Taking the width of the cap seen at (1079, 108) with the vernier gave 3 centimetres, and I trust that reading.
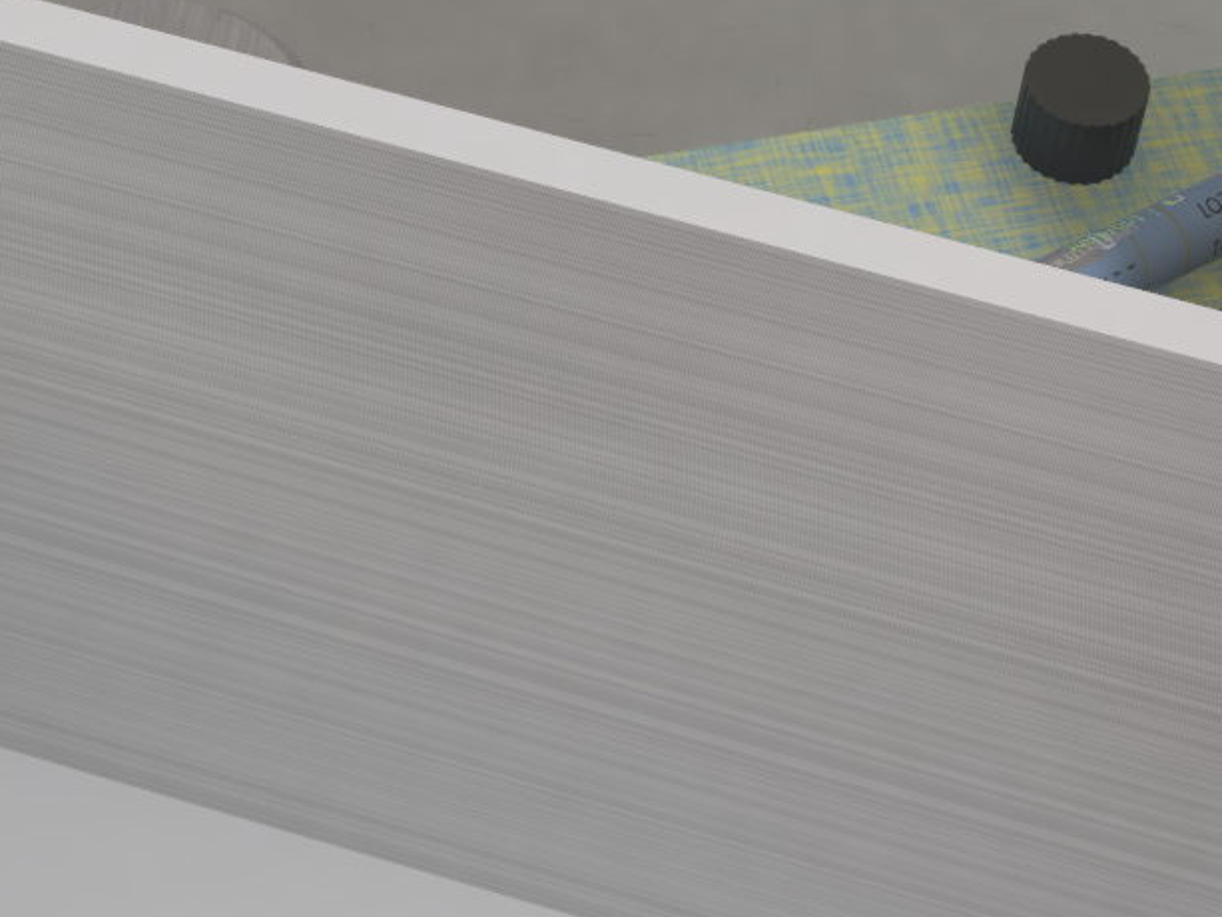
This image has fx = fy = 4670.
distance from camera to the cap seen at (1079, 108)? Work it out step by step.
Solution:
Actual size: about 3.0 cm, as given
Edge pixels: (1020, 95), (1140, 123)
Size in the image = sqrt((1140 - 1020)^2 + (123 - 95)^2) = 123 px
Depth = focal length * actual size / size in the image = 4670 * 3.0 / 123 = 113.9 cm
